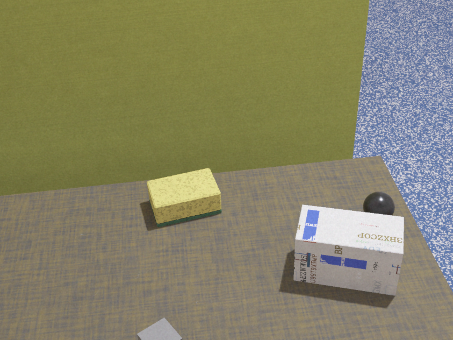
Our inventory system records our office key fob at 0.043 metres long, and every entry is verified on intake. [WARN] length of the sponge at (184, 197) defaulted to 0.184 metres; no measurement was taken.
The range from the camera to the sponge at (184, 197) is 0.887 metres.
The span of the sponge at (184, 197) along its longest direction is 0.1 metres.
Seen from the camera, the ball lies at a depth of 0.851 metres.
